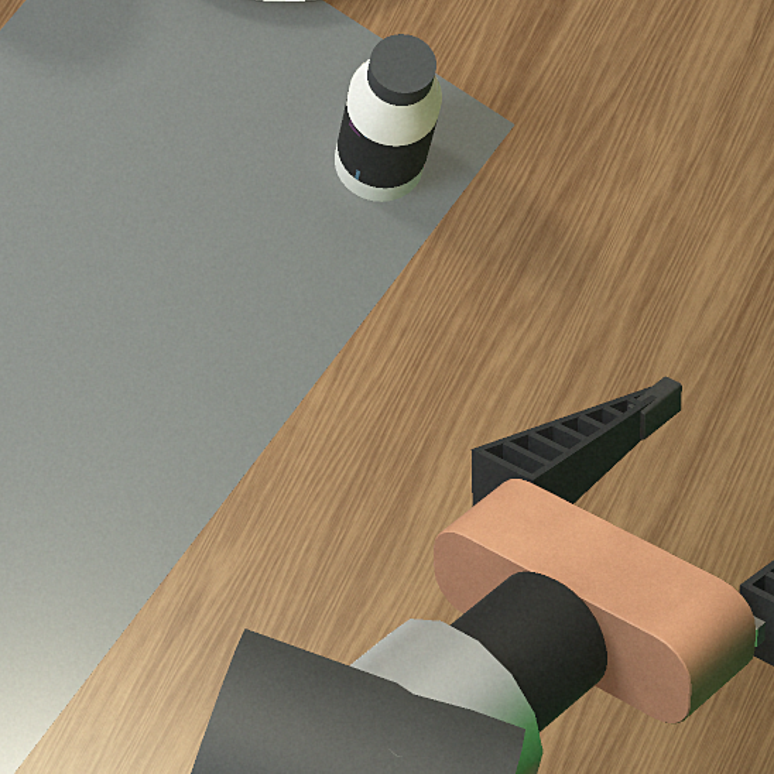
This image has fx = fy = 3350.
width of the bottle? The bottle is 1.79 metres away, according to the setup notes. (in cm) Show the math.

Distance: about 179.0 cm (given)
Edge pixels: (344, 106), (433, 128)
Apparent size = sqrt((433 - 344)^2 + (128 - 106)^2) = 92 px
Actual size = distance * apparent size / focal length = 179.0 * 92 / 3350 = 4.9 cm
